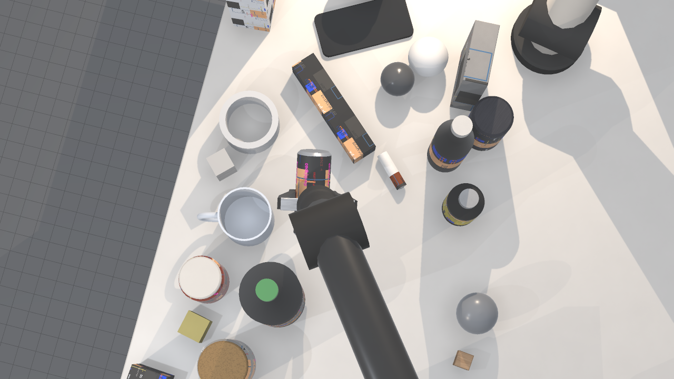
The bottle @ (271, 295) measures 0.3 ft across.
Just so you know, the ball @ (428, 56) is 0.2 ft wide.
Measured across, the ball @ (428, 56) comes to 0.2 ft.
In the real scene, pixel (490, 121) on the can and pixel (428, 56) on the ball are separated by 0.5 ft, point to point.
